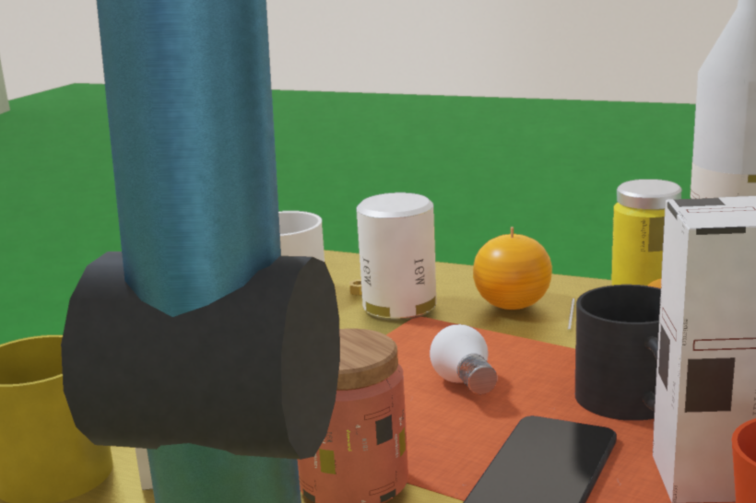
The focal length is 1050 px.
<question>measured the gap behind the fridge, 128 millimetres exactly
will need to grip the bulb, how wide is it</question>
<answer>46 millimetres</answer>
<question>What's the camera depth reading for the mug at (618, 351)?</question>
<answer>791 millimetres</answer>
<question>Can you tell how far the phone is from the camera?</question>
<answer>719 millimetres</answer>
